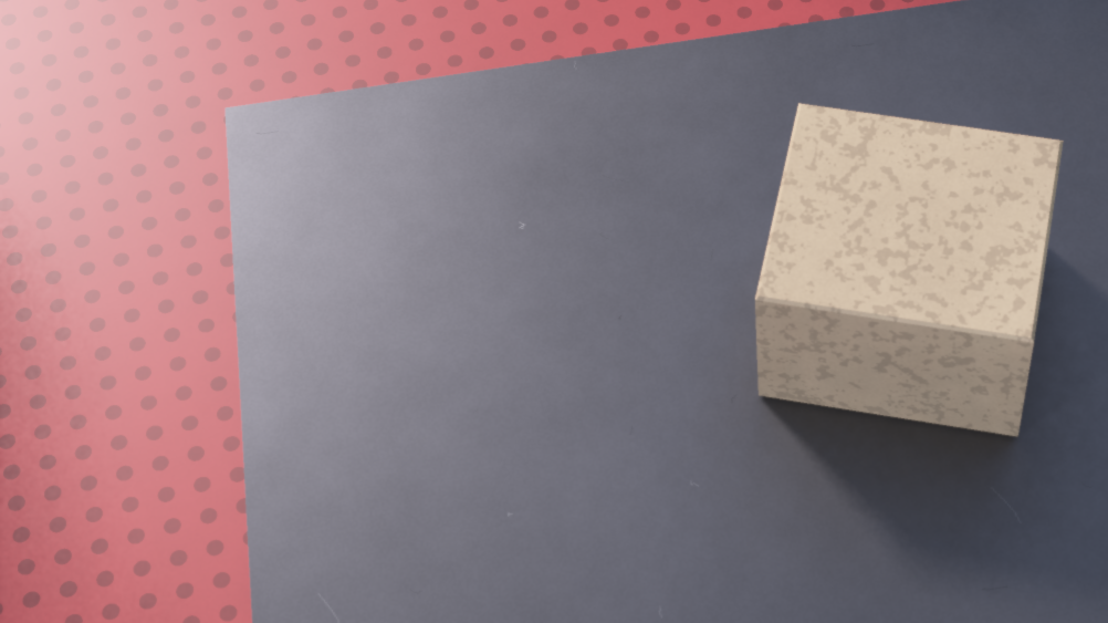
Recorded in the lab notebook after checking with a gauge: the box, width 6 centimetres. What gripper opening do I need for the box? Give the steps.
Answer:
Real size ≈ 6.0 cm (from the question)
Answer: 6.0 cm
